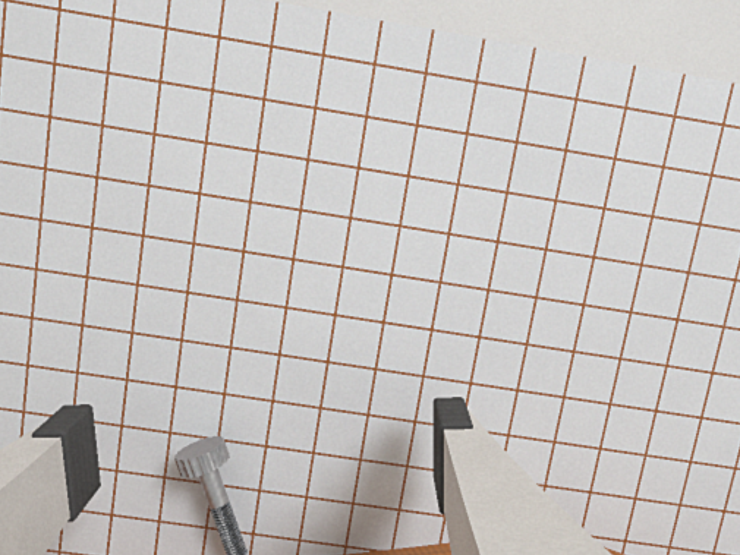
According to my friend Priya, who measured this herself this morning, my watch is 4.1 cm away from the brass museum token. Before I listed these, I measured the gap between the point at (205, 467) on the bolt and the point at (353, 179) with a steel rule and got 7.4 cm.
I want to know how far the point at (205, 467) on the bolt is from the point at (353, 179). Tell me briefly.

7.4 cm, going by the figure you gave.

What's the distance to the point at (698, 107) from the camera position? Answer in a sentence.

The depth is 16.4 cm.

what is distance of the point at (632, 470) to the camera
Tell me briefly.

17.8 cm from the camera.

